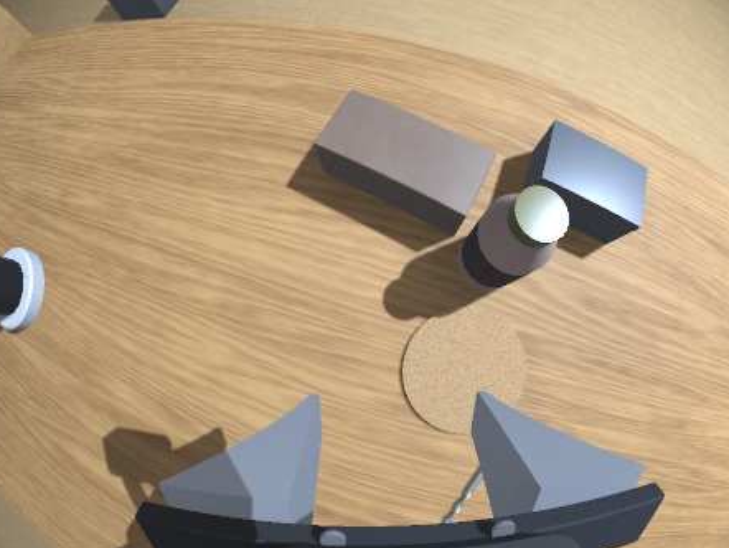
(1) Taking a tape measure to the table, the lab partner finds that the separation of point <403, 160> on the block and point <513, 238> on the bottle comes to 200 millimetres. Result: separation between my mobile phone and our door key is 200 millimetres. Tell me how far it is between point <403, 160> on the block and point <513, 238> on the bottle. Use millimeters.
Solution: 200 millimetres
